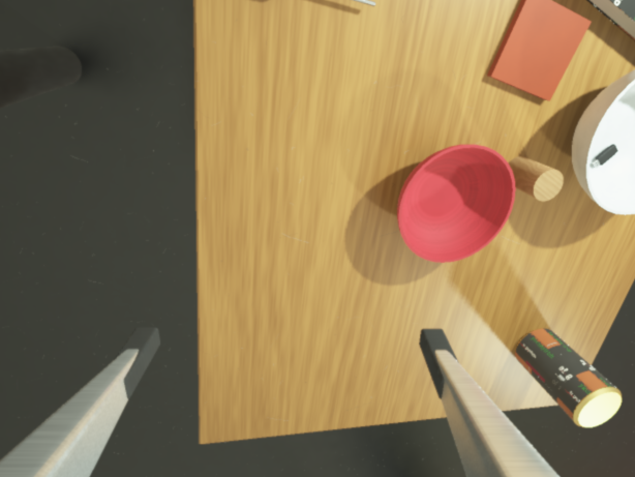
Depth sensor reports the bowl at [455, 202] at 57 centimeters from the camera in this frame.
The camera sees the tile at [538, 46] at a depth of 49.3 centimeters.
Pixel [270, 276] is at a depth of 56.5 centimeters.
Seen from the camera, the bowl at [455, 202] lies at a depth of 57 centimeters.
